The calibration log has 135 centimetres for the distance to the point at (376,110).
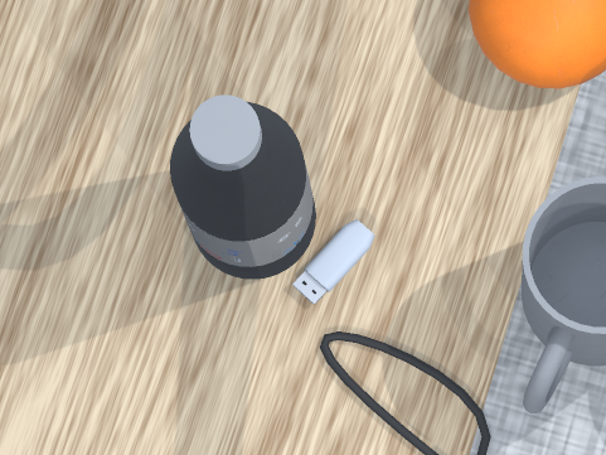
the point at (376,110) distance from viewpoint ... 135 centimetres.
